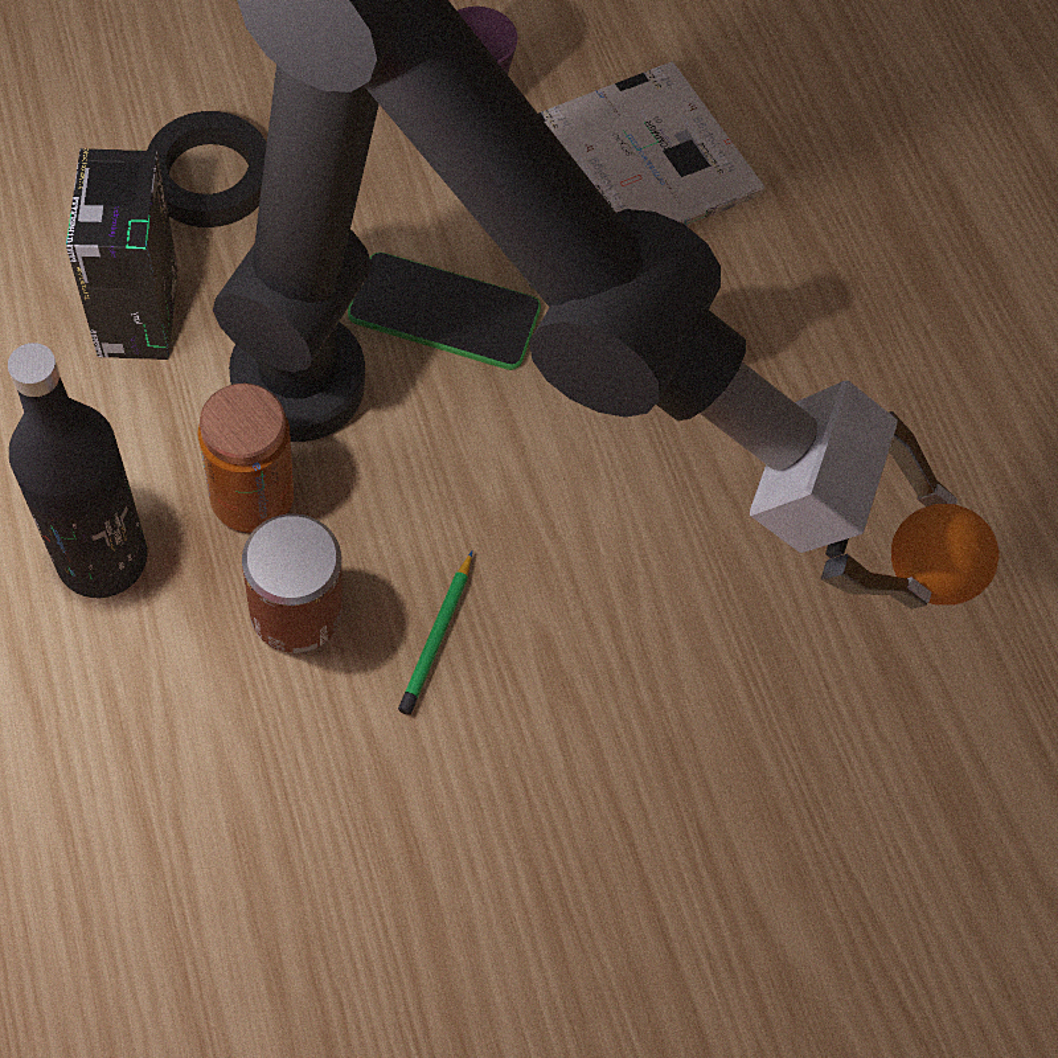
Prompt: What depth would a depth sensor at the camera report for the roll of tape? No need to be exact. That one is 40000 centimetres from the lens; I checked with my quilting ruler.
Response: I think there's been a mix-up: it looks like 139 centimetres, not 40000 centimetres.

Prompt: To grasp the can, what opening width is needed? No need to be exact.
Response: Around 7 centimetres

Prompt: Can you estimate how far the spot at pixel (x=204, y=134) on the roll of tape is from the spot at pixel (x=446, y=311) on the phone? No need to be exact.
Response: Around 29 centimetres

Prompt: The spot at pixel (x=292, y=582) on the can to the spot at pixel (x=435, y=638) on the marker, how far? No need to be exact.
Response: Around 15 centimetres

